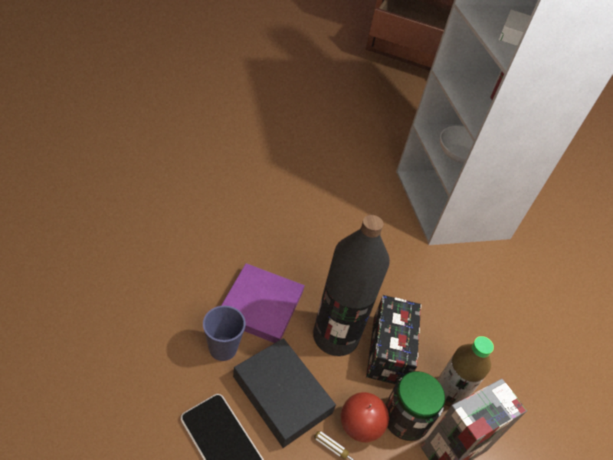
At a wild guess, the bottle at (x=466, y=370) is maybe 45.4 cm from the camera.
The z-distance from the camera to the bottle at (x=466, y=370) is 88.6 cm.
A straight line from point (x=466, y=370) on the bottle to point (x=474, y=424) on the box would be 11.8 cm long.
